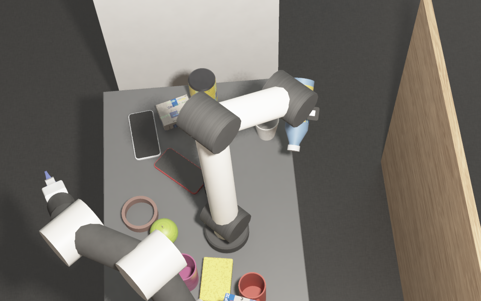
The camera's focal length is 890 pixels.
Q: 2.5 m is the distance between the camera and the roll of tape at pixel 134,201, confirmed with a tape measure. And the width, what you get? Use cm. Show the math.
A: Depth ≈ 250.0 cm (as stated)
Edge pixels: (123, 218), (157, 209)
Apparent size = √((157 - 123)² + (218 - 209)²) = 35 px
Actual size = depth × apparent size / focal length = 250.0 × 35 / 890 = 9.8 cm
